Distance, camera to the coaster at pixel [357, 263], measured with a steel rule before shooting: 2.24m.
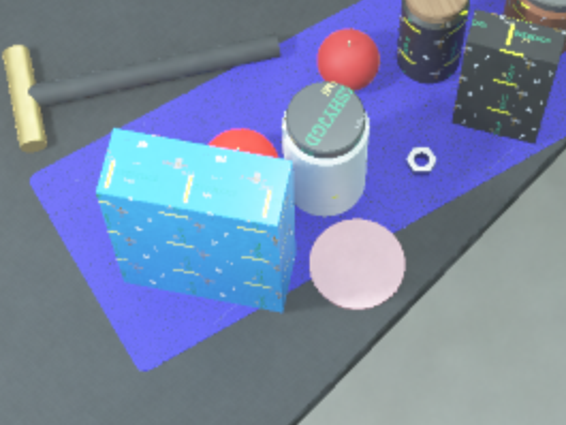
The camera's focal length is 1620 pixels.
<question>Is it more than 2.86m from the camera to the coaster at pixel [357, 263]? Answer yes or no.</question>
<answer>No</answer>
